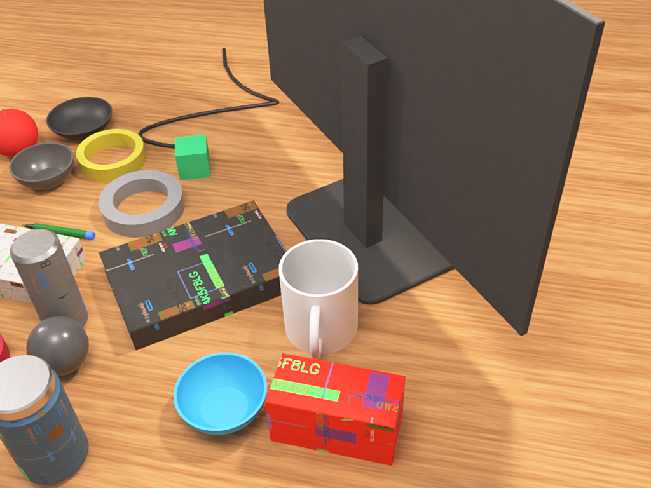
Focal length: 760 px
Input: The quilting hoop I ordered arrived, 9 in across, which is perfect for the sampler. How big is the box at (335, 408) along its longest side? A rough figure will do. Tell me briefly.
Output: close to 5 in
